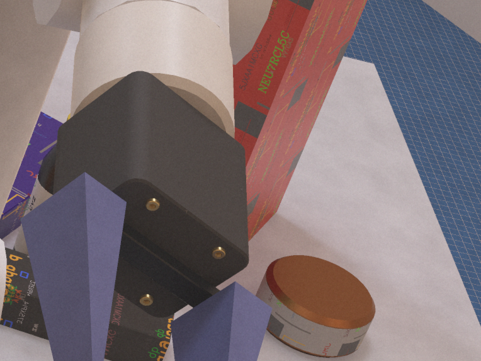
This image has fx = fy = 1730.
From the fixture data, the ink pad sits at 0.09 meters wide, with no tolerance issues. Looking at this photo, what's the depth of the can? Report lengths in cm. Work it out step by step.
Real size ≈ 8.3 cm
Edge pixels: (261, 281), (366, 331)
Size in pixels = sqrt((366 - 261)^2 + (331 - 281)^2) = 116 px
Distance = focal length * real size / size in pixels = 1730 * 8.3 / 116 = 123.8 cm
